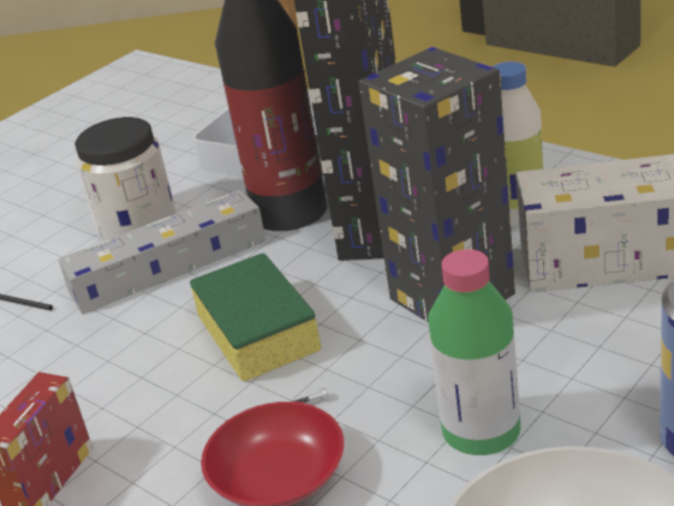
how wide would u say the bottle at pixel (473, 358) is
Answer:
5.5 cm.
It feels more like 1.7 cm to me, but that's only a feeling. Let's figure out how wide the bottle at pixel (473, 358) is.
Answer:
5.5 cm.
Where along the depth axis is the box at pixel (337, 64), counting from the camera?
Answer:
90.4 cm.
